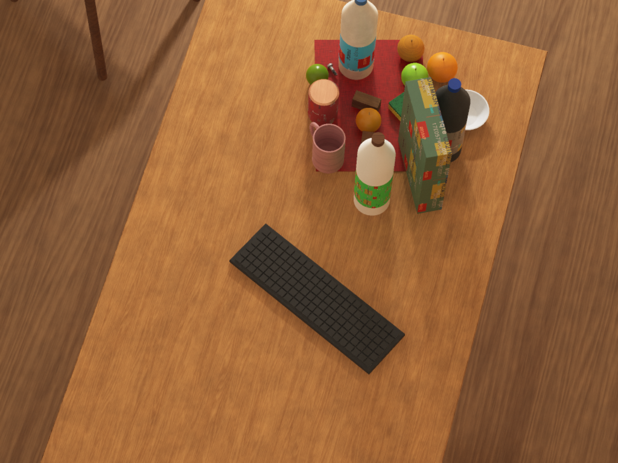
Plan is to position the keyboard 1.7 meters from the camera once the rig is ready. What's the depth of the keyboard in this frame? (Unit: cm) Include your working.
Real size ≈ 43.2 cm
Opposite edges: (247, 241), (387, 354)
Size in the image = sqrt((387 - 247)^2 + (354 - 241)^2) = 180 px
Focal length ≈ 1830 px
Depth = focal length * real size / size in the image = 1830 * 43.2 / 180 = 439.2 cm
